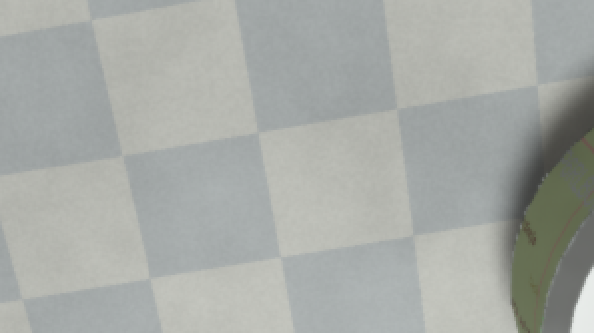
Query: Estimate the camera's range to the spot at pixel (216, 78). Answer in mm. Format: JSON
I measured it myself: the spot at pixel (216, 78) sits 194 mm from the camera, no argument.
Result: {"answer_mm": 194}
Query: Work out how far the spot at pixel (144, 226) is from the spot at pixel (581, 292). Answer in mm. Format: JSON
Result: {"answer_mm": 78}
